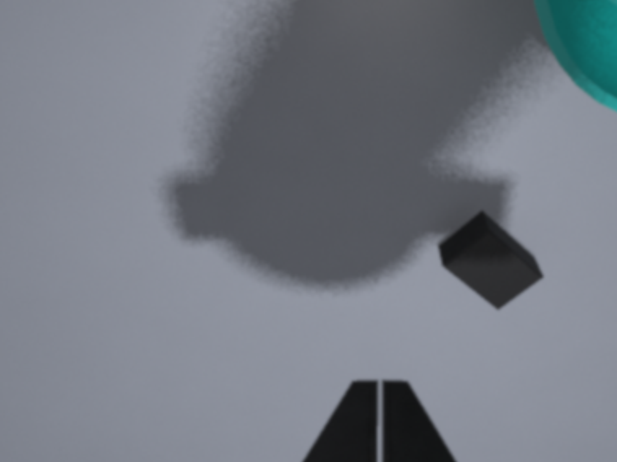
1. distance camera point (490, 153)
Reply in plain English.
I'd say 173 millimetres.
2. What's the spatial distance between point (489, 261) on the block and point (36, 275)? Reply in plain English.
It comes to 169 millimetres.
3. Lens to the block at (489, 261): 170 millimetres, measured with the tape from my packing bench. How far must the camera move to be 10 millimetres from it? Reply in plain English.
It works out to 160 millimetres.
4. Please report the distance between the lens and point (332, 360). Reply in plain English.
That's 220 millimetres.
